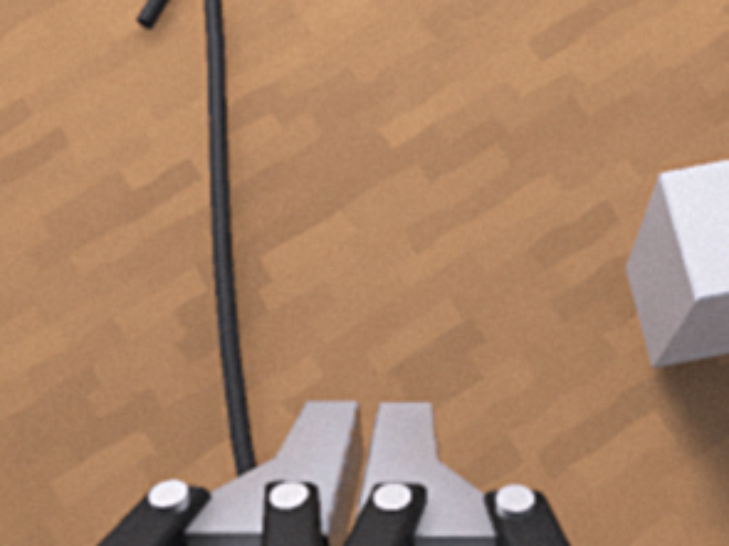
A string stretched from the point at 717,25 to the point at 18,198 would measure 25.9 centimeters.
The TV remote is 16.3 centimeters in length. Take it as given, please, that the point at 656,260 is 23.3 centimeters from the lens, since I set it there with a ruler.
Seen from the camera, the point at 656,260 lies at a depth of 23.3 centimeters.
